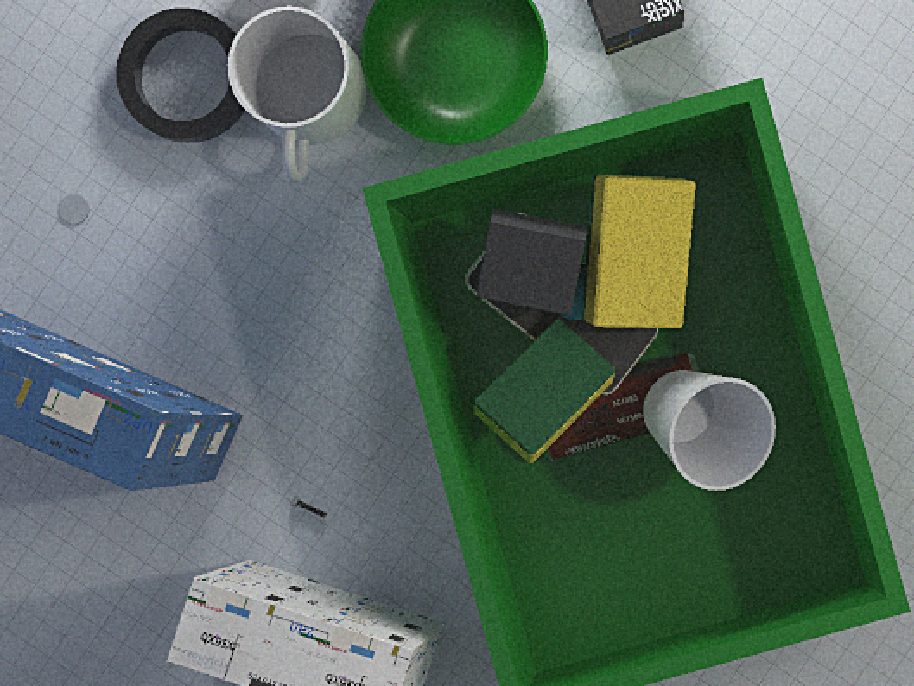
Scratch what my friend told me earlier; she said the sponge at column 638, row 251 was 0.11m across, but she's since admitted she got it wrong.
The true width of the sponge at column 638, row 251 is 0.08m.
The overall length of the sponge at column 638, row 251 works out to 0.11m.
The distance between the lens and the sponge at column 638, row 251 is 1.6m.
